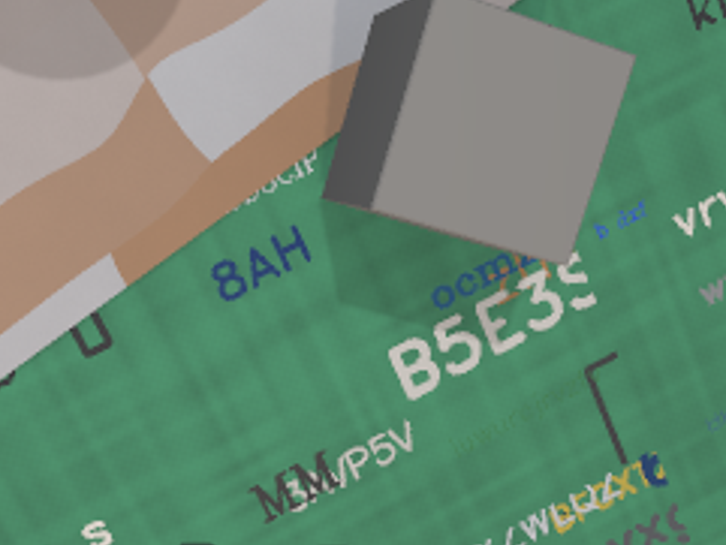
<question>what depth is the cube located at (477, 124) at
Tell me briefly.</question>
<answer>Depth: 19.1 centimeters.</answer>
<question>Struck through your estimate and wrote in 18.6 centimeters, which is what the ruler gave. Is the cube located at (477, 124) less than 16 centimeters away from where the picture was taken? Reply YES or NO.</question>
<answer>NO</answer>
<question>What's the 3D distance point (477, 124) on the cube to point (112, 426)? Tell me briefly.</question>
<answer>Straight line: 10.7 centimeters.</answer>
